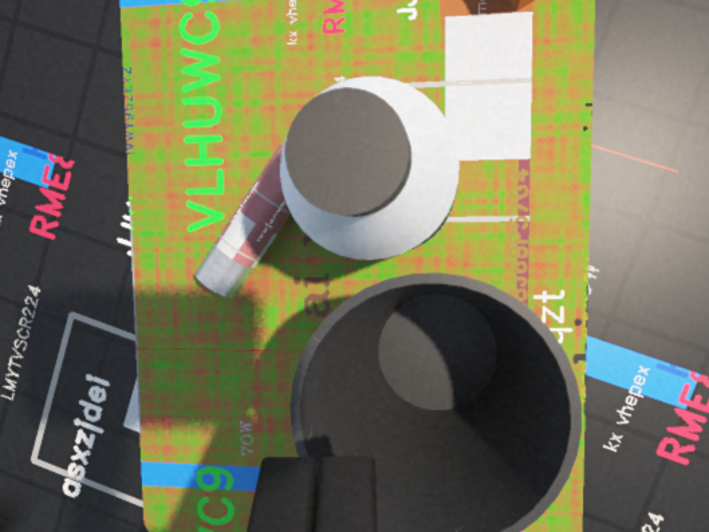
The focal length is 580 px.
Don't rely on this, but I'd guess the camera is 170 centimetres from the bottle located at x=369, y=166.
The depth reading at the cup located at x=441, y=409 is 26 centimetres.
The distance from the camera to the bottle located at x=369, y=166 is 14 centimetres.
